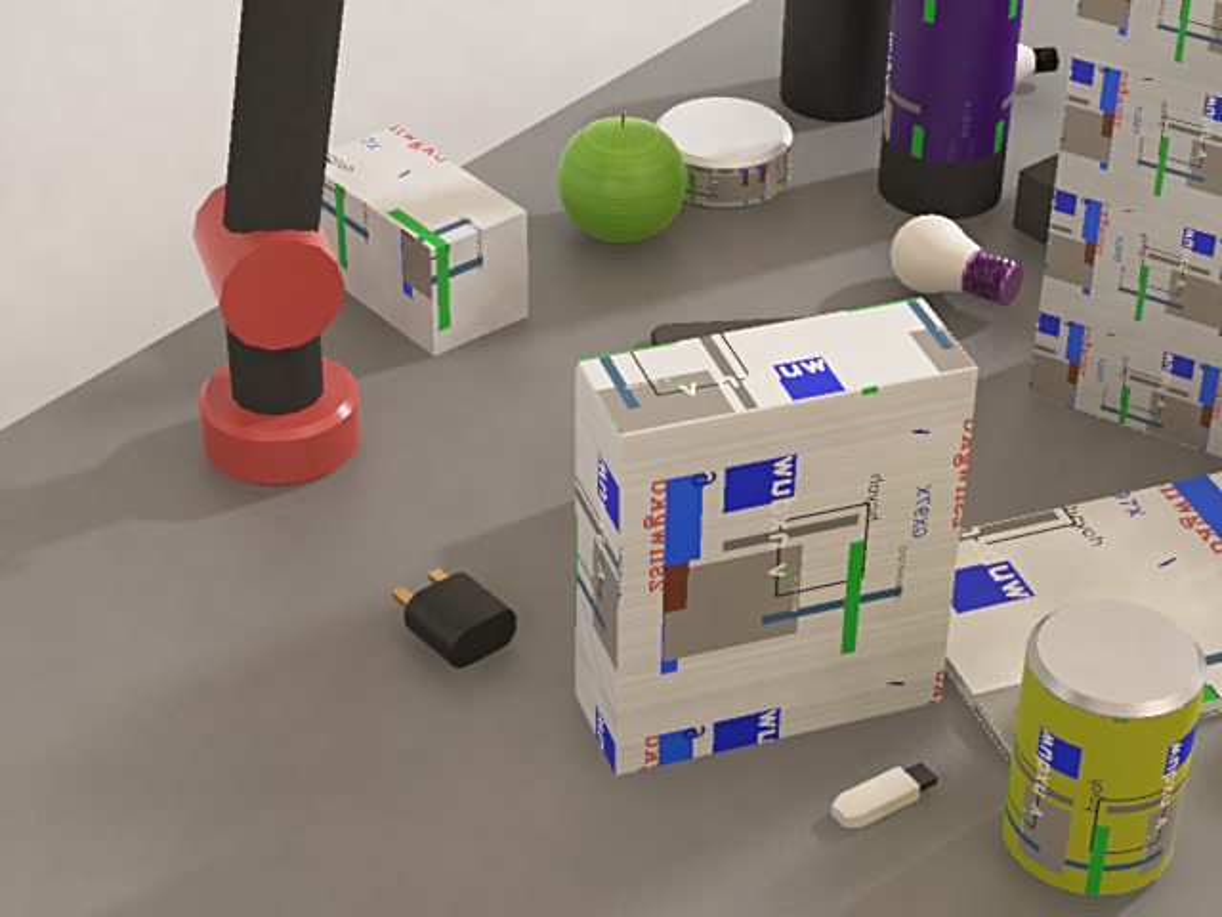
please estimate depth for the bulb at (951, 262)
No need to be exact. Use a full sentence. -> Relative to the camera, the bulb at (951, 262) sits at a depth of 58 inches.
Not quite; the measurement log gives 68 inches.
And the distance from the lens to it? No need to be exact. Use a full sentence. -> The depth of the bulb at (951, 262) is 68 inches.
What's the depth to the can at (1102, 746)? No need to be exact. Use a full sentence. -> The distance between the lens and the can at (1102, 746) is 49 inches.
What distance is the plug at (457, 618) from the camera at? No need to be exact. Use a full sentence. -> The camera depth at the plug at (457, 618) is 57 inches.
